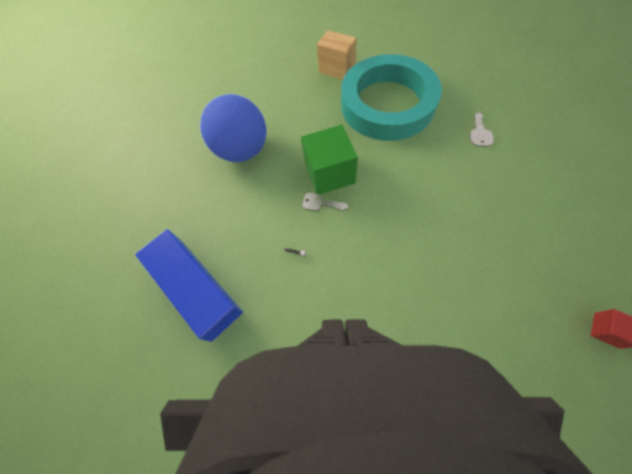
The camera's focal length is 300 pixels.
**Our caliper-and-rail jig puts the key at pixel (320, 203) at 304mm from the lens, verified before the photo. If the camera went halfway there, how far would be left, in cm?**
15.2

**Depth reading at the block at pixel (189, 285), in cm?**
25.2

